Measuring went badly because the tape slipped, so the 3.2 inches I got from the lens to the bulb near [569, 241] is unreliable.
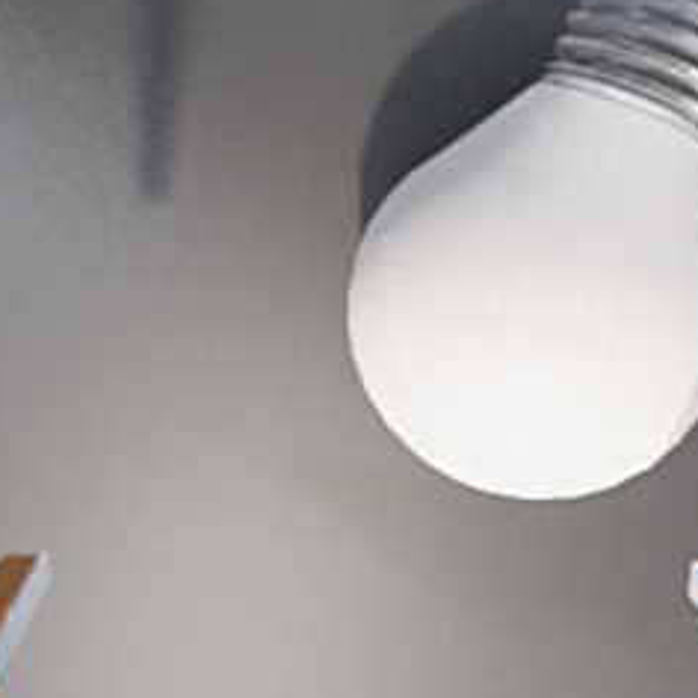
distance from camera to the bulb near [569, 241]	4.4 inches
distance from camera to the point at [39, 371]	6.5 inches
